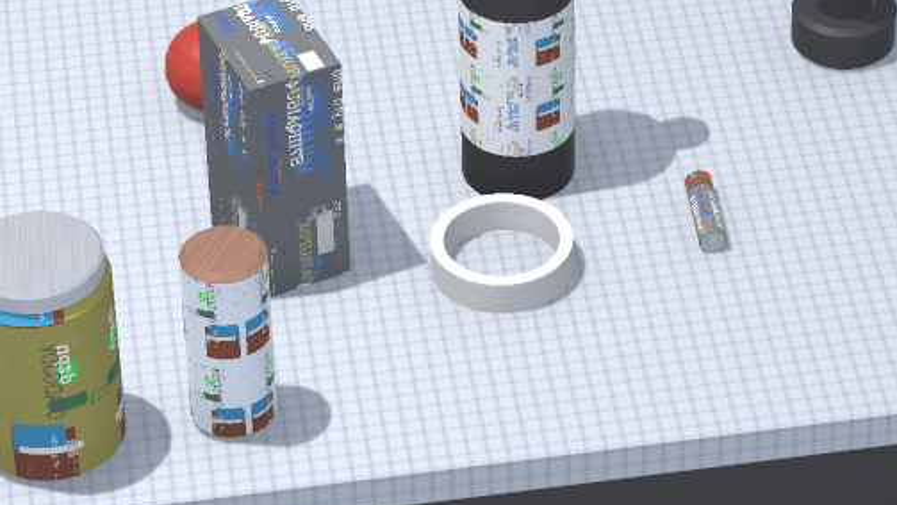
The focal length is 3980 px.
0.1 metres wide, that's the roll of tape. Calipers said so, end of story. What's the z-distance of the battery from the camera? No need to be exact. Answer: approx. 2.9 metres
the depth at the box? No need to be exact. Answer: approx. 2.7 metres
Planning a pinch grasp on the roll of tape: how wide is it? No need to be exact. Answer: 0.1 metres
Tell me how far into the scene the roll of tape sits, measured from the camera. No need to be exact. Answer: approx. 2.8 metres
